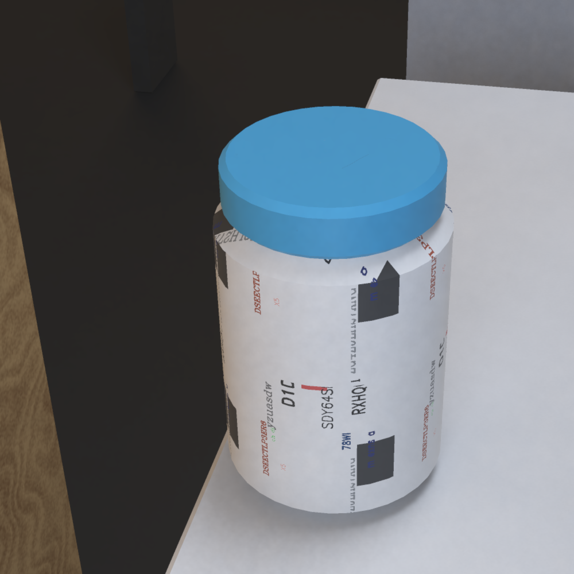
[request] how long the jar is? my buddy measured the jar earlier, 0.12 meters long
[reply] 0.12 meters, as you mentioned.
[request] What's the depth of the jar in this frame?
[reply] It's 0.312 meters away.
